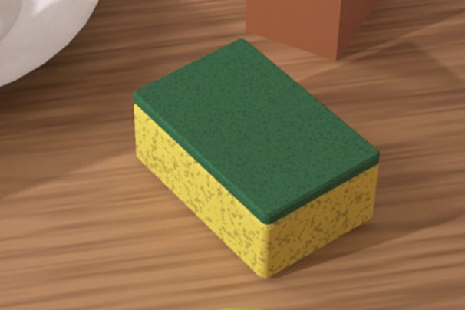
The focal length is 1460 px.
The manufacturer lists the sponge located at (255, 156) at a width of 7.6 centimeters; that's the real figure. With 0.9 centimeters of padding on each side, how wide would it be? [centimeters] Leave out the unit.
9.4
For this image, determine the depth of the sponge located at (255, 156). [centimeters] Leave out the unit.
64.5
